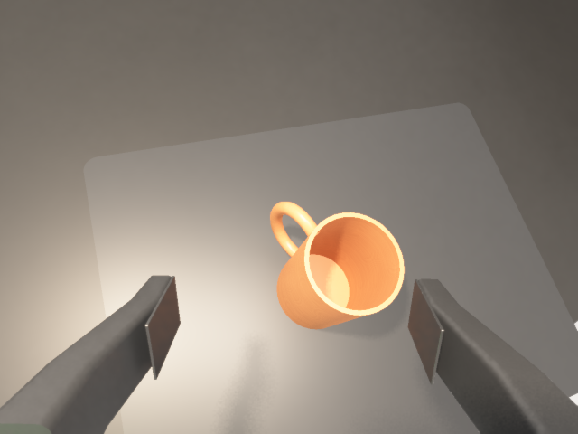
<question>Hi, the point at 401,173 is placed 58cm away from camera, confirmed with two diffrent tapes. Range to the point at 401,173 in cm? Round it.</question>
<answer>58cm.</answer>
